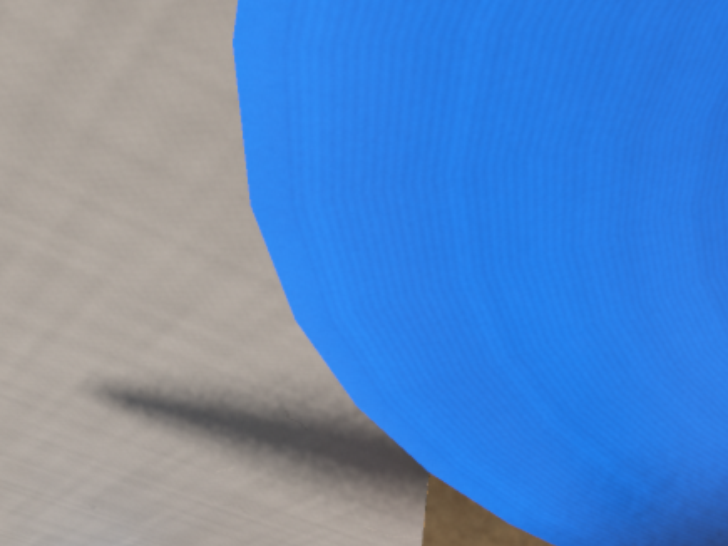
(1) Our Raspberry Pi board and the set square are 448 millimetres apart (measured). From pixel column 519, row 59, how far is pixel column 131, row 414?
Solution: about 109 millimetres
